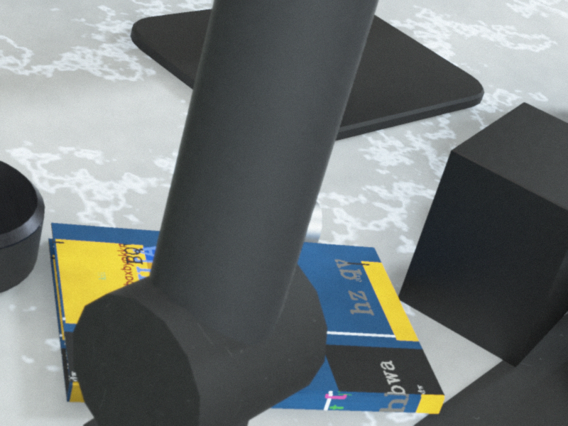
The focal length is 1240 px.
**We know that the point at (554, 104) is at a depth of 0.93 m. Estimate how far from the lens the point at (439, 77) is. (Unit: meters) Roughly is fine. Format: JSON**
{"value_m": 0.89}

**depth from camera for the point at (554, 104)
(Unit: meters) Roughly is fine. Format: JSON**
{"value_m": 0.93}

